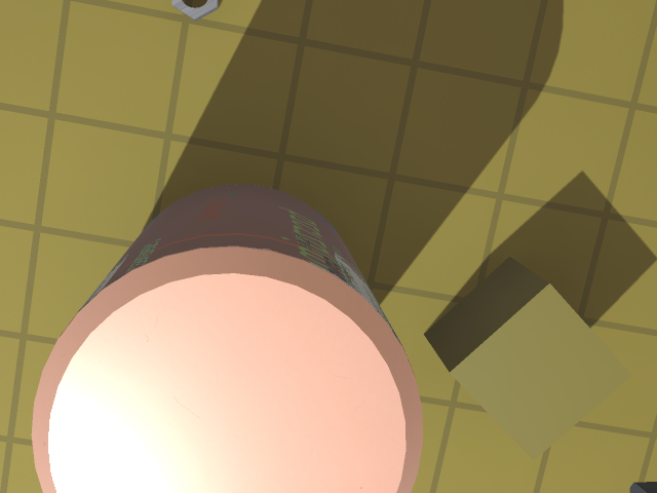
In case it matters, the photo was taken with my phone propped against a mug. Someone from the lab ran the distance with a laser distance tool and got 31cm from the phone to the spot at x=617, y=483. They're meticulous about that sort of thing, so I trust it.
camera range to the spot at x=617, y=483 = 31cm.
